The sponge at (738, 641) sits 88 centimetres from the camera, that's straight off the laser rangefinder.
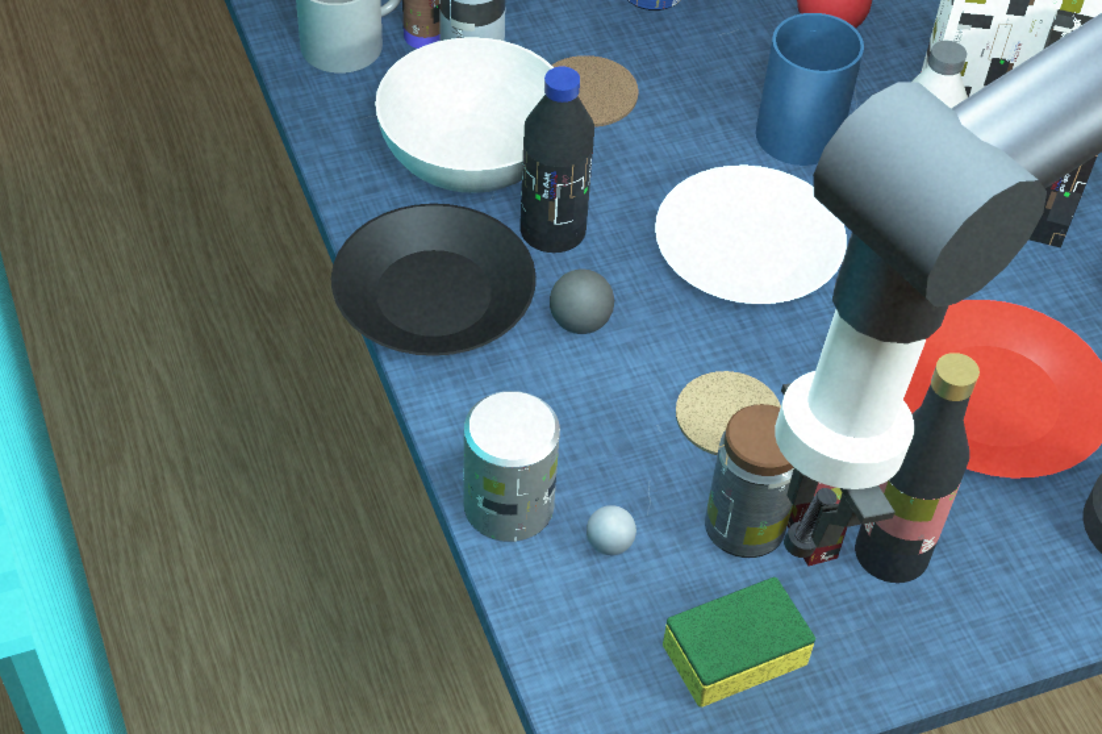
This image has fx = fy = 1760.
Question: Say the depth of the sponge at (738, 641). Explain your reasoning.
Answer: Depth ~ 88.0 cm (given)
There's nothing to calculate: the depth is 88.0 cm.
